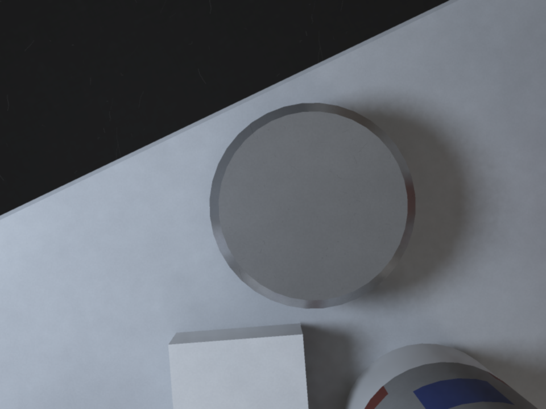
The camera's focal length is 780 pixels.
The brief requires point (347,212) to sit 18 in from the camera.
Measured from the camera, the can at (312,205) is 13 in away.
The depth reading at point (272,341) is 13 in.
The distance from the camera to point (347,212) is 13 in.
